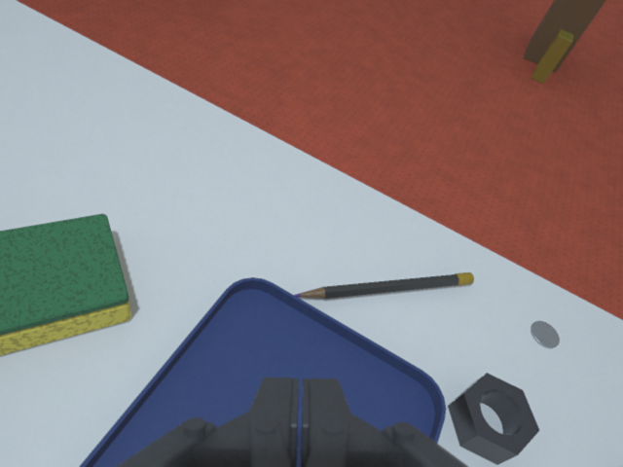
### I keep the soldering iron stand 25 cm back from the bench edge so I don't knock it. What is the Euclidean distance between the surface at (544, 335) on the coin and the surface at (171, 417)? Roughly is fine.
About 25 cm

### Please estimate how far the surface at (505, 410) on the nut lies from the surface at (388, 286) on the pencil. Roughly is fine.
About 10 cm

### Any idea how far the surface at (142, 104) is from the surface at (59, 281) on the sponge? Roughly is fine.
About 19 cm

